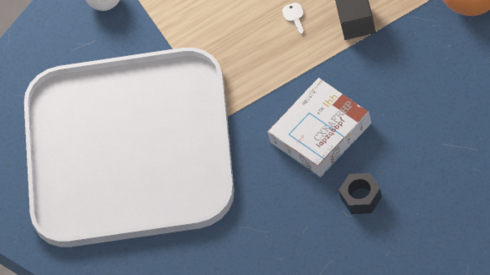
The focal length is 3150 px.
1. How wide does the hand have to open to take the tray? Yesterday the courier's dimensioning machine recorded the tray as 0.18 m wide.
0.18 m
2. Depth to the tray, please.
2.78 m
